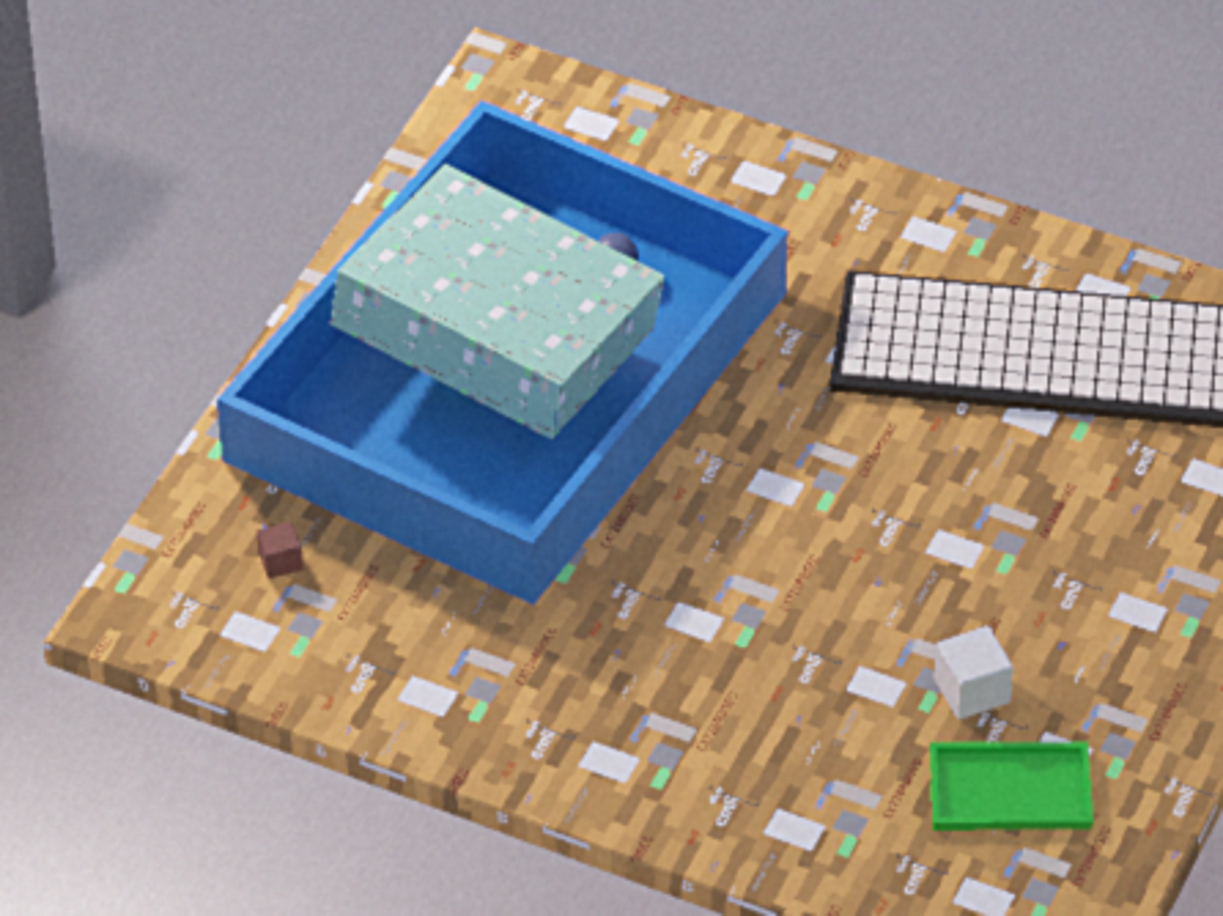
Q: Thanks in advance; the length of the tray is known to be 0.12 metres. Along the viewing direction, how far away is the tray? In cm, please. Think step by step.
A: Real size = 12.0 cm (as stated)
Edge pixels: (930, 787), (1090, 787)
Size in the image = 1090 - 930 = 160 px
Focal length: about 5860 px
Distance = focal length * real size / size in the image = 5860 * 12.0 / 160 = 439.5 cm
